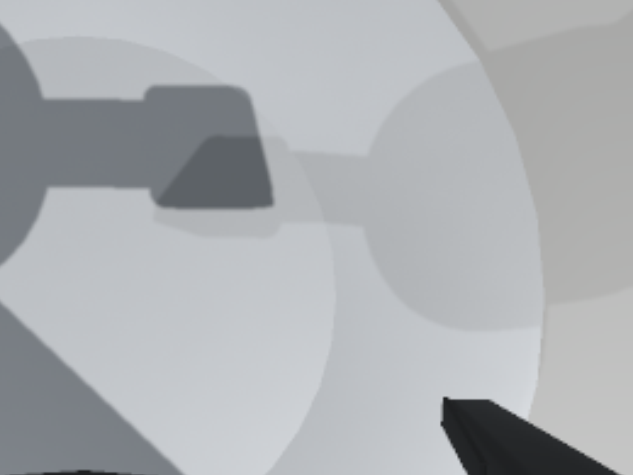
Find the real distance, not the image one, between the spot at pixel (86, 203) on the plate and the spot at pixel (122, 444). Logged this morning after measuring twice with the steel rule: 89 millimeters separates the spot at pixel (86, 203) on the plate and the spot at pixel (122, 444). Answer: A straight line from the spot at pixel (86, 203) on the plate to the spot at pixel (122, 444) would be 89 millimeters long.
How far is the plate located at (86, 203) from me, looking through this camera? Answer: The distance between the lens and the plate located at (86, 203) is 350 millimeters.
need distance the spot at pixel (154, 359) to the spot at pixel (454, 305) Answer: Straight-line distance, the spot at pixel (154, 359) to the spot at pixel (454, 305): 108 millimeters.
